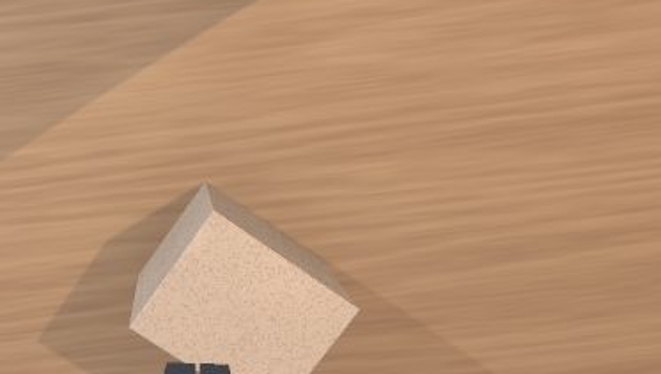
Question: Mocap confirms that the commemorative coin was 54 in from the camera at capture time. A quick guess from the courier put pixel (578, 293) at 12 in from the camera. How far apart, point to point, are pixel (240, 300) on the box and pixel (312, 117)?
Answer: about 4.4 in

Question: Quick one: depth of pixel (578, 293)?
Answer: about 14.4 in

